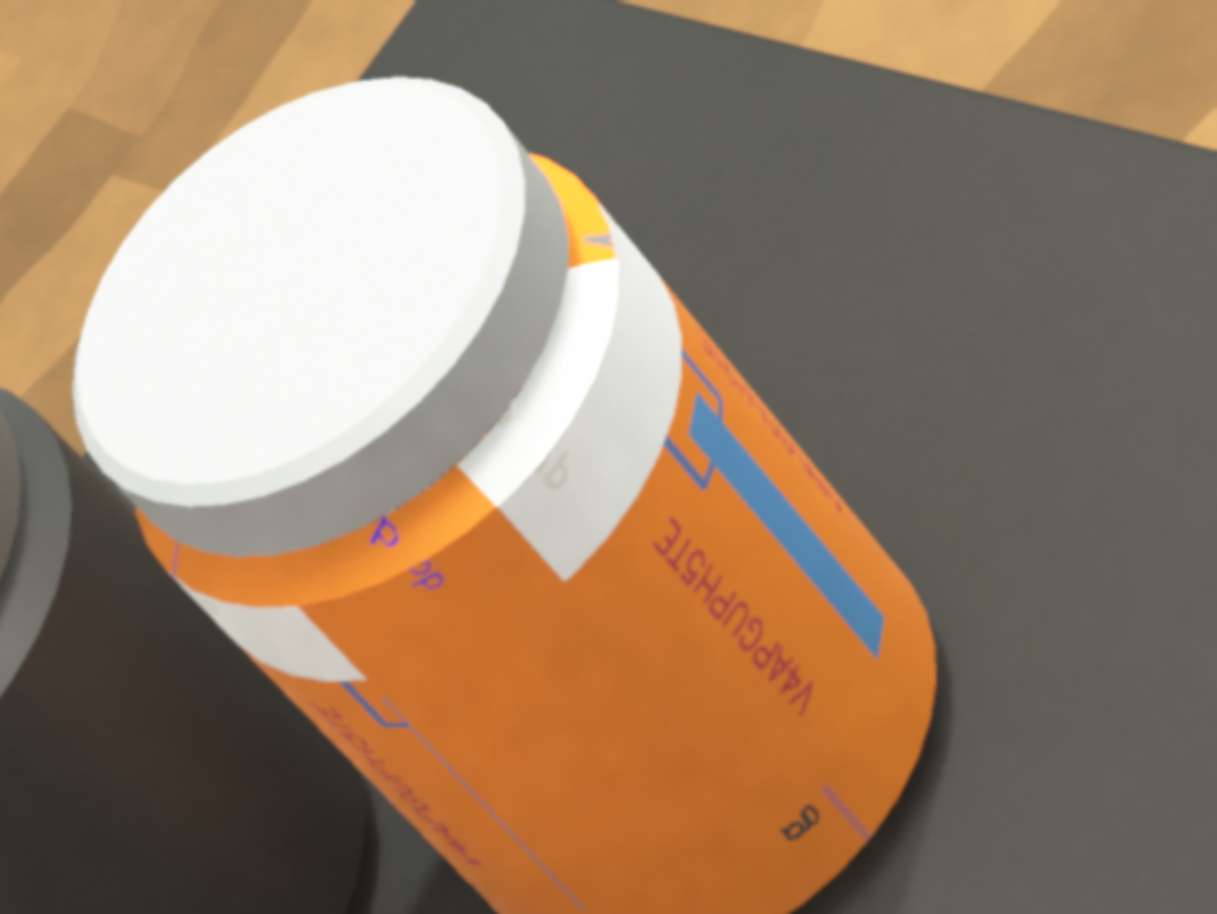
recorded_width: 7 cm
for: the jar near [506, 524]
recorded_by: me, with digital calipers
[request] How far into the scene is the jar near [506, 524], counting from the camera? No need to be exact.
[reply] 70 cm.
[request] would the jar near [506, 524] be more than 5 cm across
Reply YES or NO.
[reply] YES.
